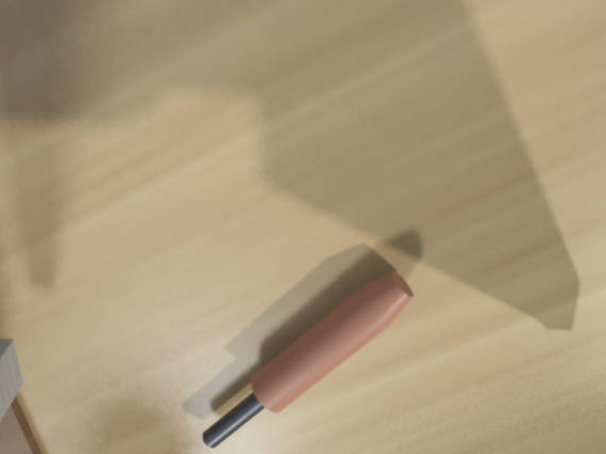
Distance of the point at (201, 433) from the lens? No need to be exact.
15 centimeters
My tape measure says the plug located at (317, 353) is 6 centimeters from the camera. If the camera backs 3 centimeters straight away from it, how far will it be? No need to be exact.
9 centimeters
